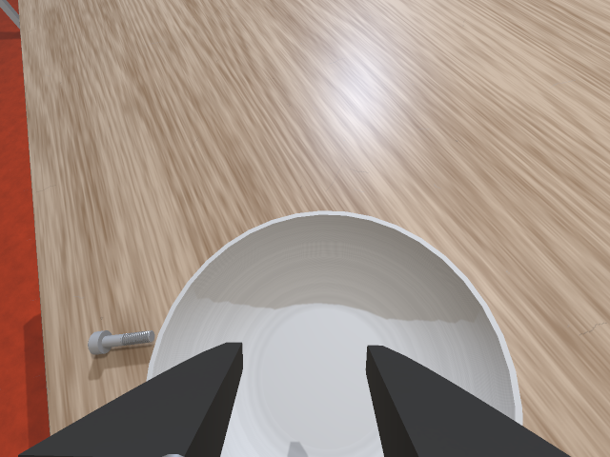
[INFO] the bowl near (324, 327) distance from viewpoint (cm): 21
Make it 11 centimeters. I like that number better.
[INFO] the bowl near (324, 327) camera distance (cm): 21
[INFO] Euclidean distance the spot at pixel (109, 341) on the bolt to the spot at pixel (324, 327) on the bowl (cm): 15
